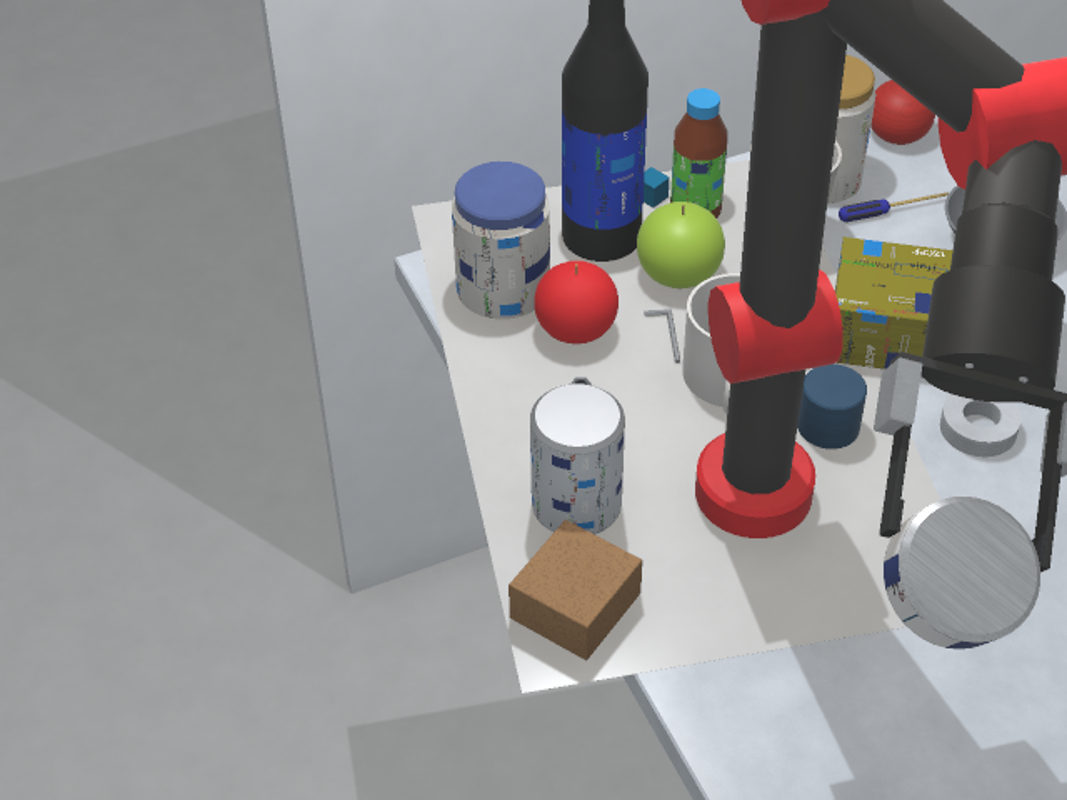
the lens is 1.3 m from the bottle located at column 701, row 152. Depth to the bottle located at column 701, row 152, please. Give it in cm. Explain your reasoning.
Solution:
Distance: about 130.0 cm (your figure)
So the depth is 130.0 cm.
